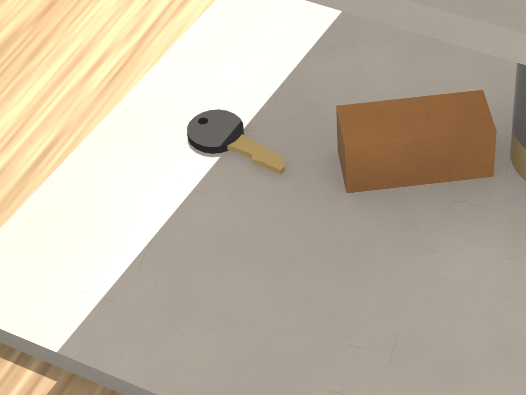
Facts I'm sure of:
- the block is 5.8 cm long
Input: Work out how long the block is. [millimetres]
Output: 58 millimetres
